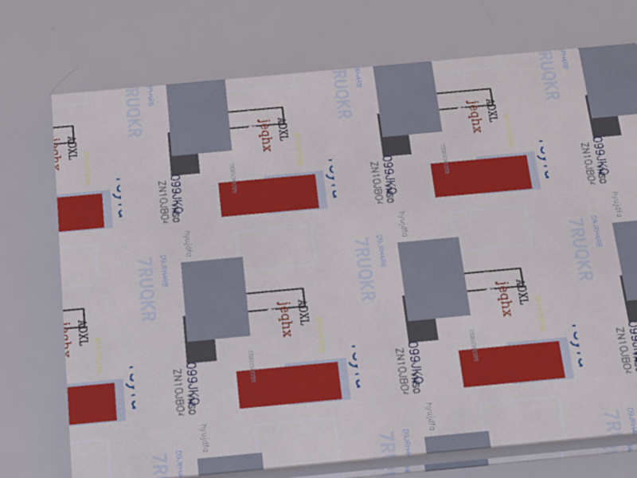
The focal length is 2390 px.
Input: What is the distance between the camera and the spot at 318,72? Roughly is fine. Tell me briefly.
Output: Roughly 26 in.
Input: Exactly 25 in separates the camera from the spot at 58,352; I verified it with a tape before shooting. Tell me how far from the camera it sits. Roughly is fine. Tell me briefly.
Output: You said it's 25 in.
